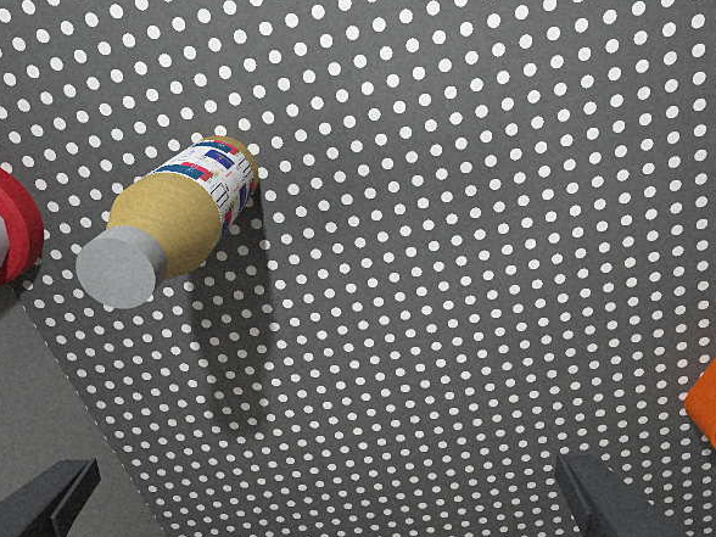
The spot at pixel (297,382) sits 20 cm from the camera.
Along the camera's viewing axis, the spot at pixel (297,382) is 20 cm out.
